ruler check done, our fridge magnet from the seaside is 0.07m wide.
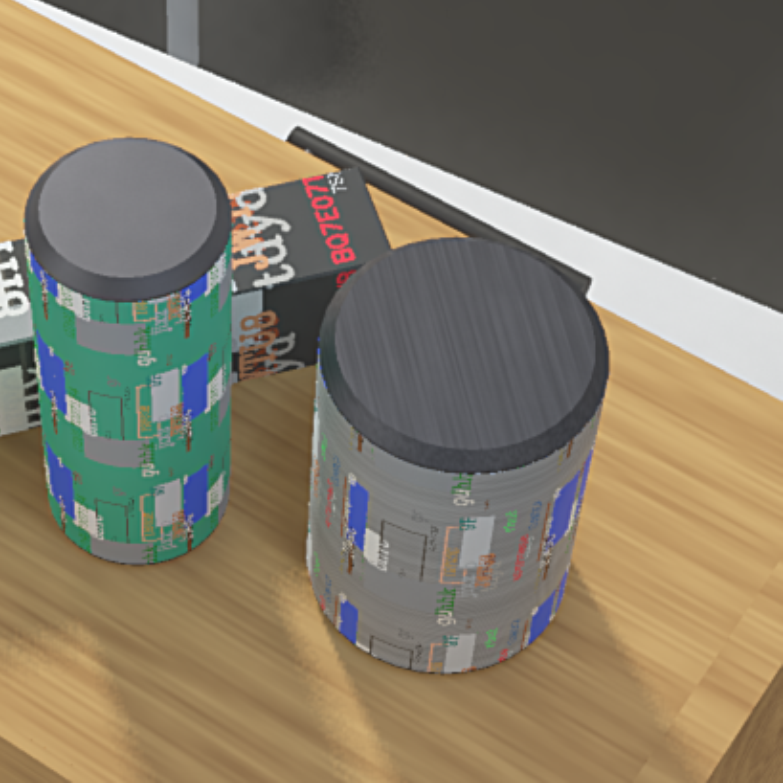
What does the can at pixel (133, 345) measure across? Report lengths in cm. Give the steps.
Depth ≈ 70.1 cm
Opposite edges: (35, 351), (230, 351)
Size in pixels = 230 − 35 = 195 px
Focal length ≈ 2660 px
True size = depth × size in pixels / focal length = 70.1 × 195 / 2660 = 5.1 cm
